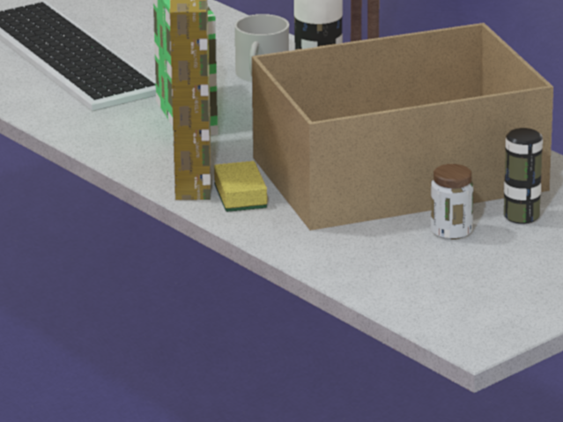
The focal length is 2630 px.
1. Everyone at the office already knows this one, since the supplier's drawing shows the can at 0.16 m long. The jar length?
0.12 m
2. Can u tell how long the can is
0.16 m
